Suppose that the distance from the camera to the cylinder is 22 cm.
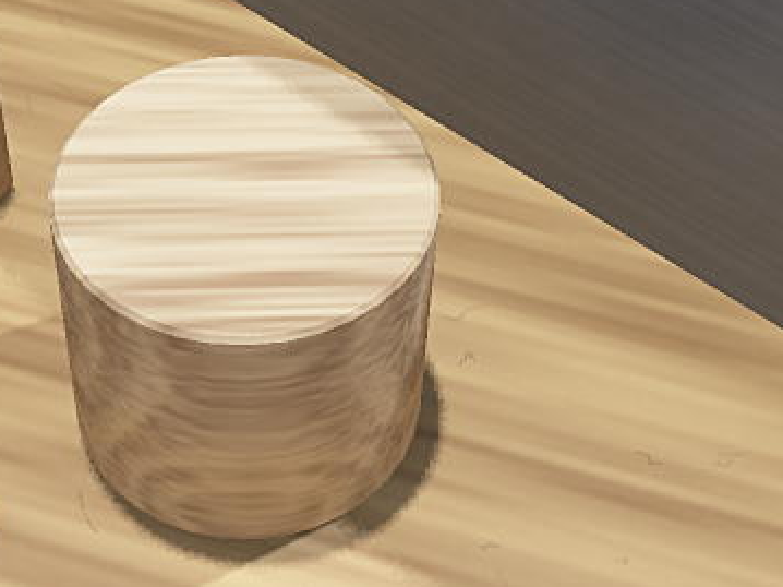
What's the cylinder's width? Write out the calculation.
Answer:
Depth = 22.0 cm (as stated)
Opposite edges: (59, 296), (430, 296)
Apparent size = 430 − 59 = 371 px
Focal length ≈ 1790 px
Physical size = depth × apparent size / focal length = 22.0 × 371 / 1790 = 4.6 cm
